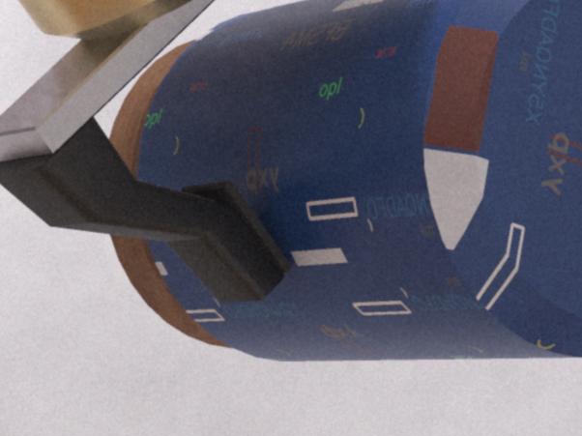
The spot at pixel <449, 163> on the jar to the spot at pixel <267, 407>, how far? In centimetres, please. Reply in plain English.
I'd say 26.4 cm.
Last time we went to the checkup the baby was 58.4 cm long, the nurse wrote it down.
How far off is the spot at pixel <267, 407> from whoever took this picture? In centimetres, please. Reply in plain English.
I'd estimate 67.2 cm.
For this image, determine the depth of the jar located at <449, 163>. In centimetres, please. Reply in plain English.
I'd estimate 41.6 cm.
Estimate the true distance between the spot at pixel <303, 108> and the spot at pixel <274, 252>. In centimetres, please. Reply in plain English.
~2.7 cm
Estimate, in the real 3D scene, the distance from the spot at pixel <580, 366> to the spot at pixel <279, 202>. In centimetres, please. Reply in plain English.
The distance is about 24.7 cm.
